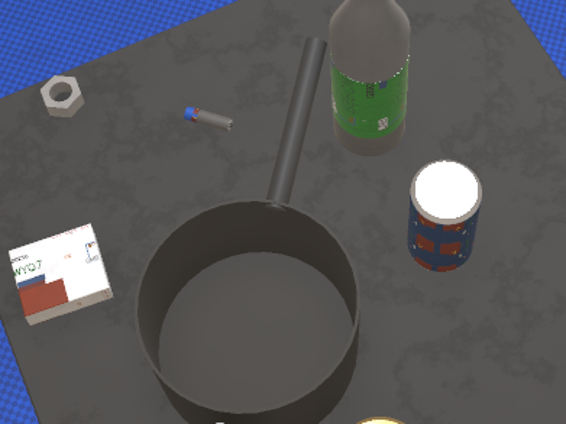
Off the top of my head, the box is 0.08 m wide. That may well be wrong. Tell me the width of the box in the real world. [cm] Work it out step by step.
Depth ≈ 123.1 cm
Edges: (18, 288), (102, 260)
Span in pixels = √((102 − 18)² + (288 − 260)²) = 89 px
Focal length ≈ 1270 px
Actual span = depth × span in pixels / focal length = 123.1 × 89 / 1270 = 8.6 cm
